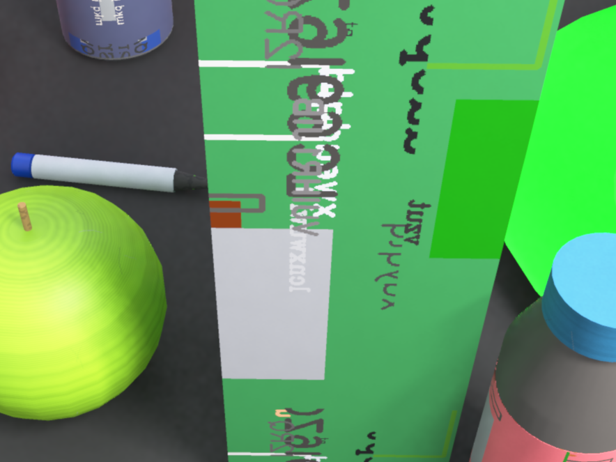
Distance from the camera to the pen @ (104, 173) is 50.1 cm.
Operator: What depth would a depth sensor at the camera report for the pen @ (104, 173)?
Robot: 50.1 cm.
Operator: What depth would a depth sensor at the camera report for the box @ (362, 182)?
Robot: ~27.3 cm.
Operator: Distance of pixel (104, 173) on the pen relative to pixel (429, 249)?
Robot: ~25.1 cm.
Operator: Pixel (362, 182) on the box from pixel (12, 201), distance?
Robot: ~16.9 cm.
